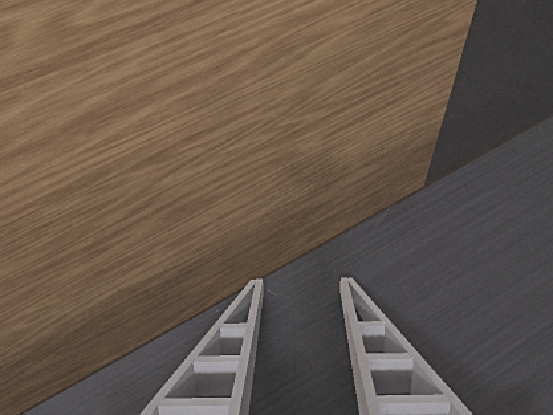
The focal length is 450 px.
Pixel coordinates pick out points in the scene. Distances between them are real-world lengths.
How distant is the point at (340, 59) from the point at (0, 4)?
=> about 38.3 centimetres
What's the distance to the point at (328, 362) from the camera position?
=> about 14.5 centimetres
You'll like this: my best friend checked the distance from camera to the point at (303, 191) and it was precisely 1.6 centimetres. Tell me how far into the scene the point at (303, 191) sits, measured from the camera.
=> I think there's been a mix-up: it looks like 79.7 centimetres, not 1.6 centimetres.
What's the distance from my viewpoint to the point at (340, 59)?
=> about 59.8 centimetres
